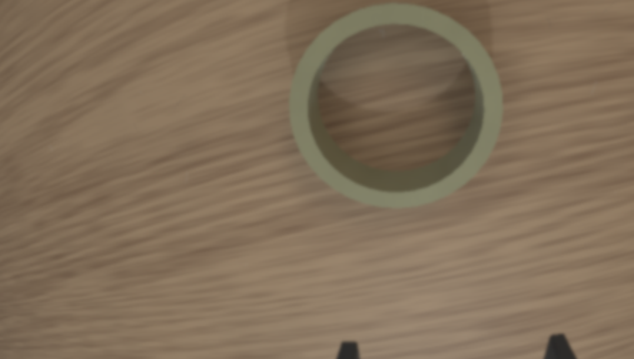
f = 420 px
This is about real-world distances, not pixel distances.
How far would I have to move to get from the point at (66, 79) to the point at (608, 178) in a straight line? I get 32cm.
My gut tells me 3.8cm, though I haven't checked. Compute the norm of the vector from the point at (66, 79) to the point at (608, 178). Somewhere around 32cm.
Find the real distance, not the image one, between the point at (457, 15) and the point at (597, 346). About 25.5cm.
